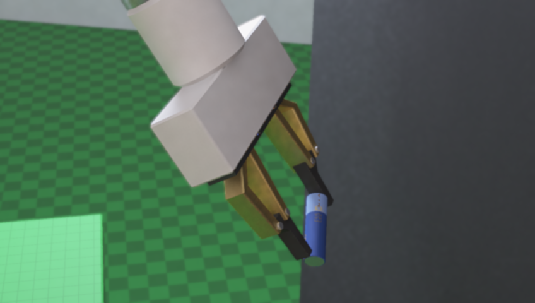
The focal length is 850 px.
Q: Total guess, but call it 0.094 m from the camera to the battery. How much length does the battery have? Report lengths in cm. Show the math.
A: Distance ≈ 57.1 cm
Opposite edges: (314, 266), (317, 193)
Apparent size = √((317 − 314)² + (266 − 193)²) = 73 px
Physical size = distance × apparent size ÷ focal length = 57.1 × 73 ÷ 850 = 4.9 cm
